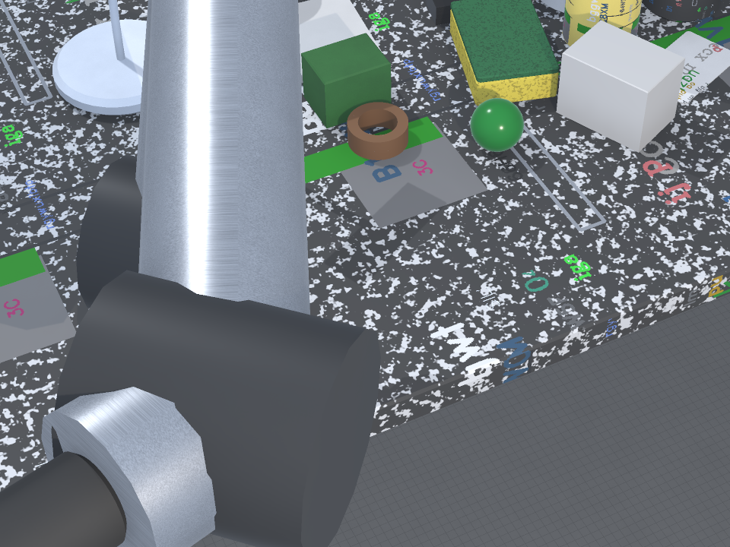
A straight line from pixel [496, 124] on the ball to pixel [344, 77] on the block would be 12.9cm long.
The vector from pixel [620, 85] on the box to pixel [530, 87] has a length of 9.1cm.
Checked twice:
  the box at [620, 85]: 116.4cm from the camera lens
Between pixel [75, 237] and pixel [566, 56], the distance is 41.7cm.
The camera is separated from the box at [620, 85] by 116.4cm.
